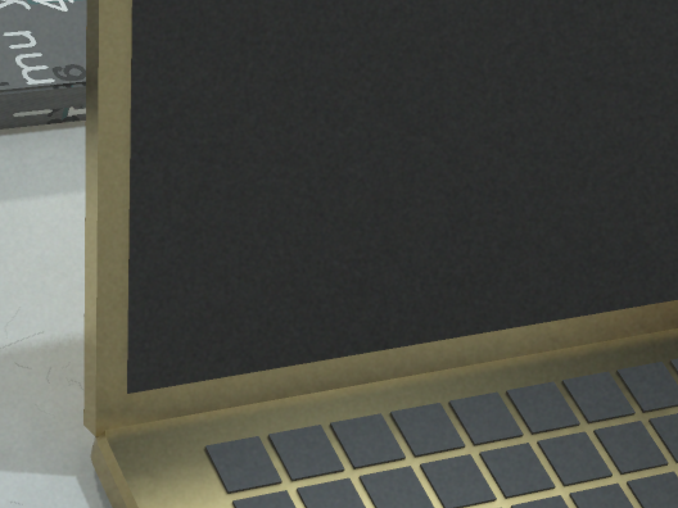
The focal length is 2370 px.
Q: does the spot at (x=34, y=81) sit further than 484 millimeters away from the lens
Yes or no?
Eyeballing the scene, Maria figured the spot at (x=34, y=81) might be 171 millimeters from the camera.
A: yes
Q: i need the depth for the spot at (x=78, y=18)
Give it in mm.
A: 742
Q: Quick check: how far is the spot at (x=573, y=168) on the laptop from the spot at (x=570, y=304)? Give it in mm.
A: 42
